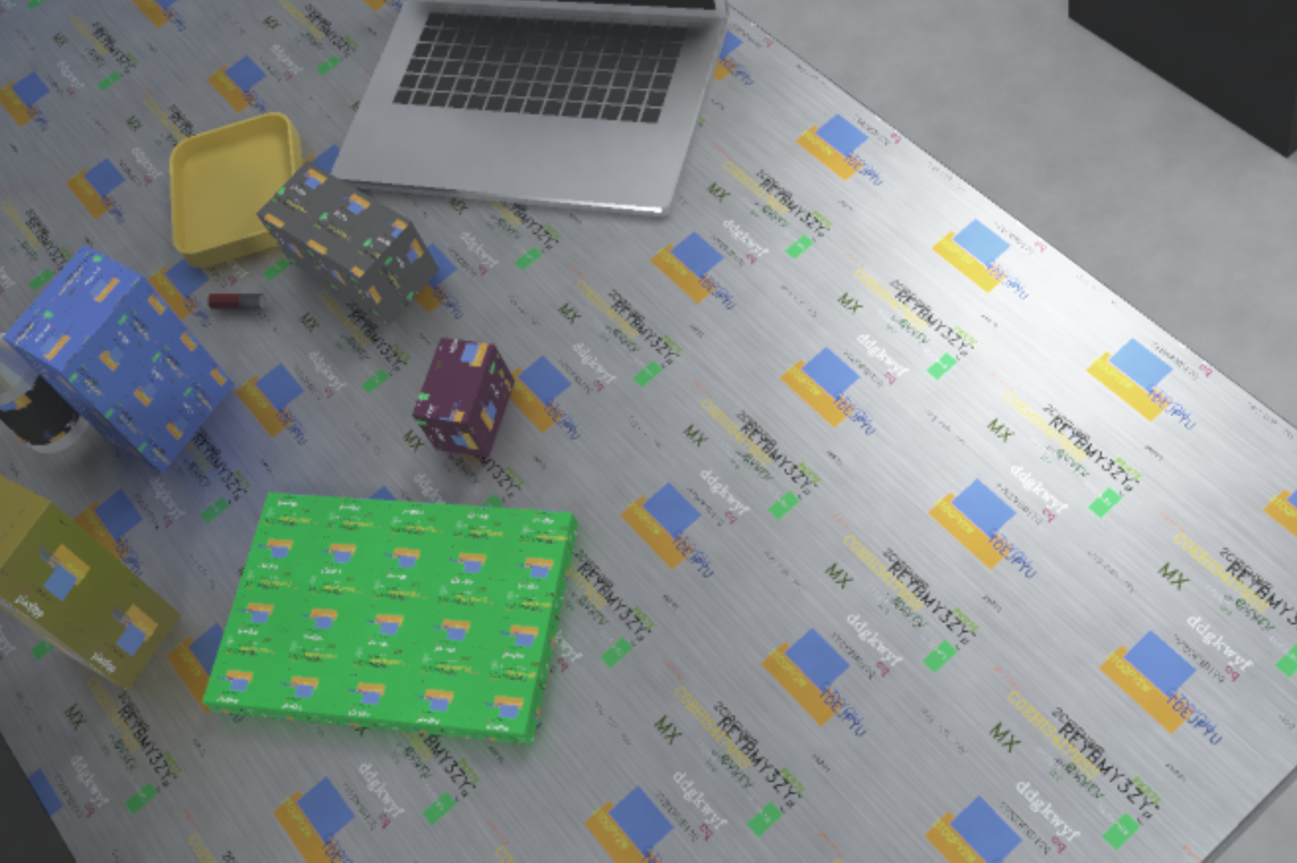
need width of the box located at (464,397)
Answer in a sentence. Edge to edge, the box located at (464,397) spans 0.07m.
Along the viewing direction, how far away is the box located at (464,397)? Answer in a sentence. The camera sees the box located at (464,397) at a depth of 1.36m.
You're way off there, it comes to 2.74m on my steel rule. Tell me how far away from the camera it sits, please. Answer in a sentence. The distance from the camera to the box located at (464,397) is 2.74m.
